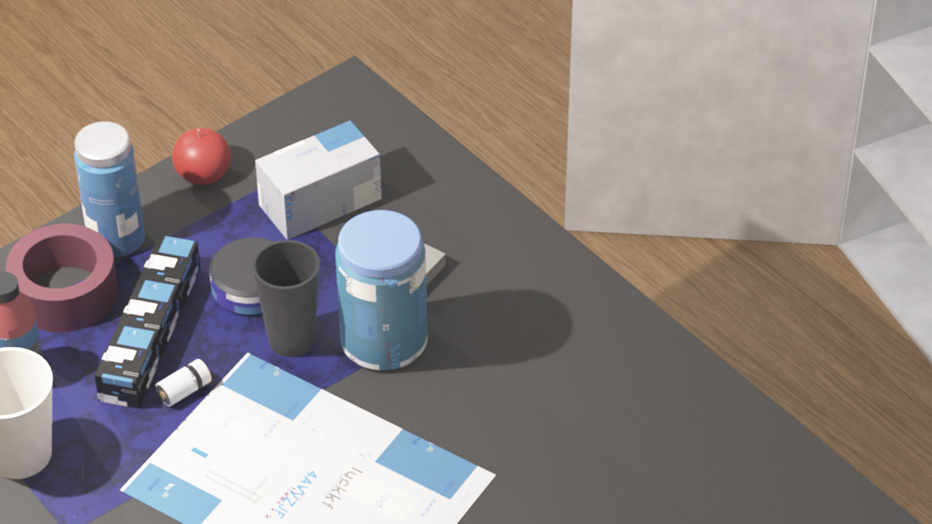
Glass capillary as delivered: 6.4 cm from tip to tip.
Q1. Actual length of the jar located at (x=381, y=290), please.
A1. About 16 cm, I think.

